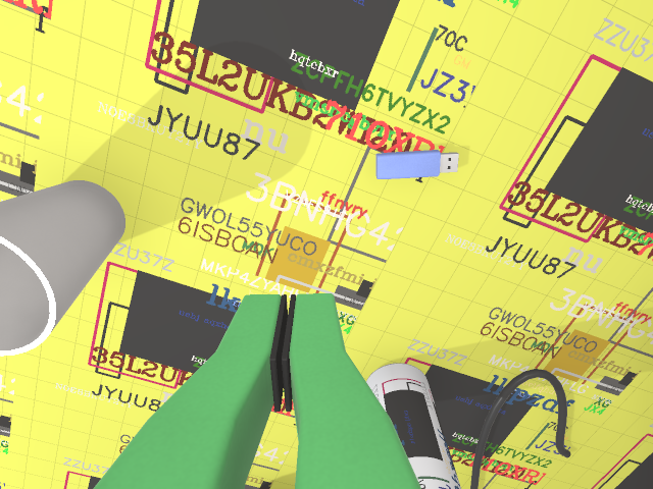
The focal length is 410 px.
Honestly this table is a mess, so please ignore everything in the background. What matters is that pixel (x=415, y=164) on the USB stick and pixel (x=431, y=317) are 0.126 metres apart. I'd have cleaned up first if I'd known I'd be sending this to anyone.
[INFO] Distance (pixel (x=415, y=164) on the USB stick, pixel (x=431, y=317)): 0.126 metres
